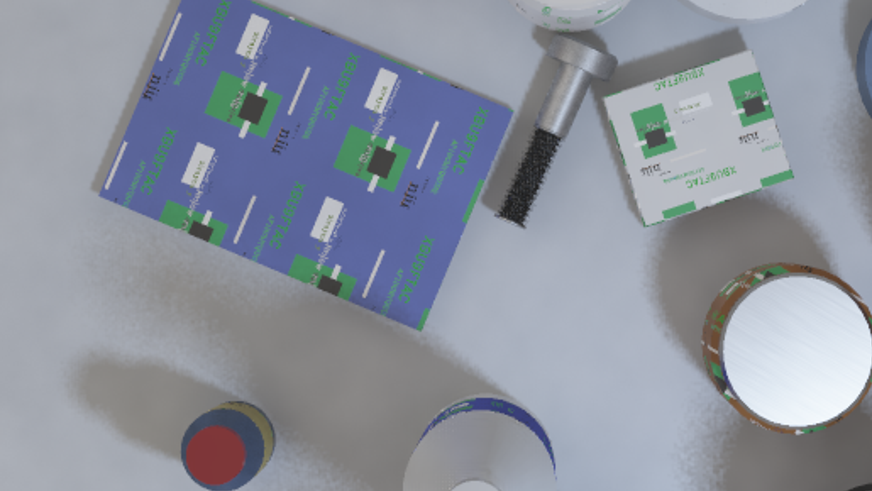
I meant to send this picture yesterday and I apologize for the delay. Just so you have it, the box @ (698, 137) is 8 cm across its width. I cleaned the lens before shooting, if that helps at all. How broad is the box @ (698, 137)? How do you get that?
Physical size ≈ 8.0 cm (your figure)
So the width is 8.0 cm.
